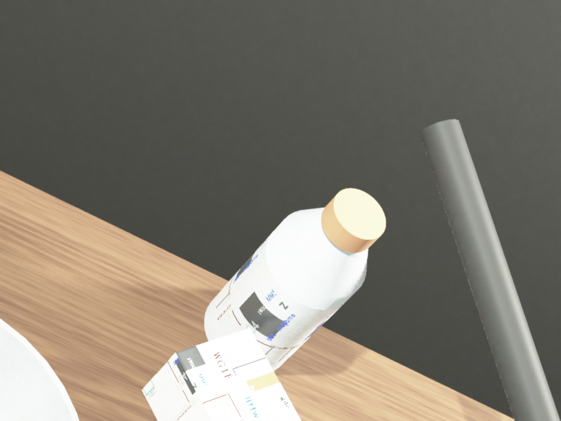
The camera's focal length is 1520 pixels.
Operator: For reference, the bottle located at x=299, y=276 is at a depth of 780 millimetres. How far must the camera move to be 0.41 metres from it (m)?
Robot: 0.37 metres
